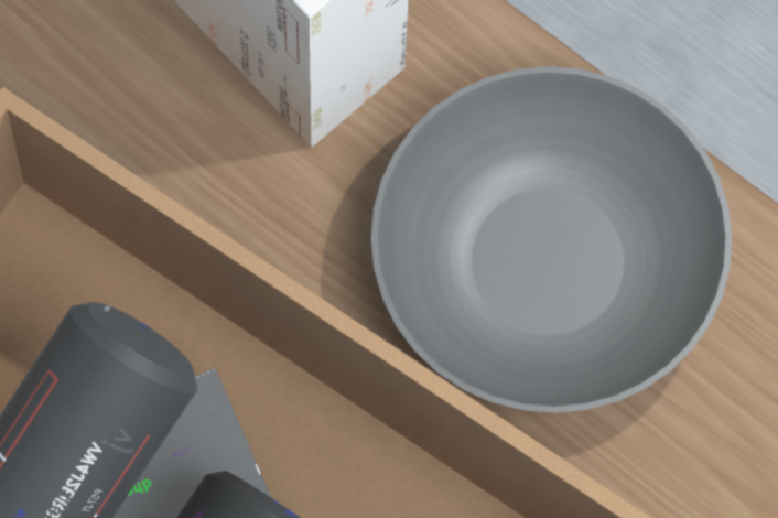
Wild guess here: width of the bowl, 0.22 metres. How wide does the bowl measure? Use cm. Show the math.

Distance from the camera ≈ 217.6 cm
Endpoints: (426, 114), (676, 364)
Span in the image = √((676 - 426)² + (364 - 114)²) = 354 px
Focal length ≈ 4550 px
Actual span = distance from the camera · span in the image / focal length = 217.6 · 354 / 4550 = 16.9 cm
